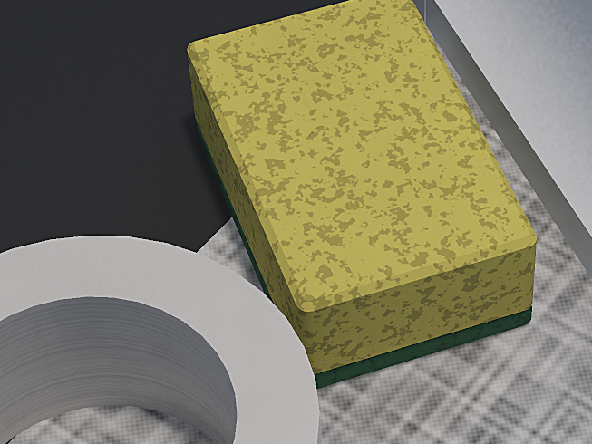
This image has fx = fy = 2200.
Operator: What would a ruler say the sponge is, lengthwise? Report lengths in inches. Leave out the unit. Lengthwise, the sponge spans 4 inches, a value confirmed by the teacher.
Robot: 4
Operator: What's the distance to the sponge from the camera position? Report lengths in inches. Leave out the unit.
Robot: 22
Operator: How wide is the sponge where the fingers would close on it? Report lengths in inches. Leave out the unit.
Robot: 2.8
